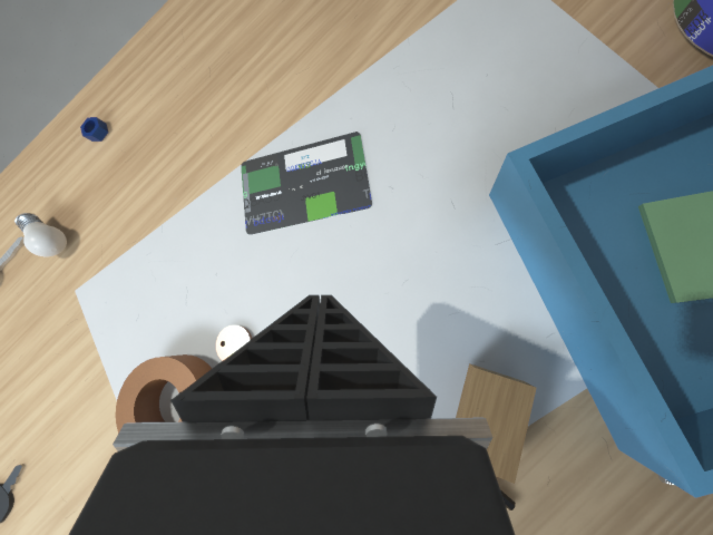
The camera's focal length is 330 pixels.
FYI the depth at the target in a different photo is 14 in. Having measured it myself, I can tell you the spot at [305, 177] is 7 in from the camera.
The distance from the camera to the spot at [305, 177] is 7 in.
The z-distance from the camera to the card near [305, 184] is 7 in.
